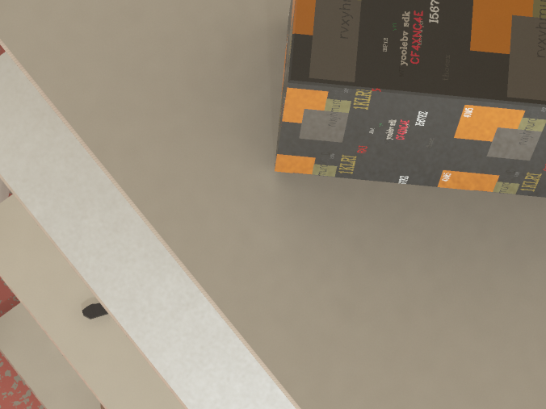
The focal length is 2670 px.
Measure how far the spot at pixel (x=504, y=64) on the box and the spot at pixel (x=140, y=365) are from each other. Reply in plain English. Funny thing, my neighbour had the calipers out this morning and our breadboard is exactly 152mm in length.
I get 519mm.

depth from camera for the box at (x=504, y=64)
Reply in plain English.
About 973mm.

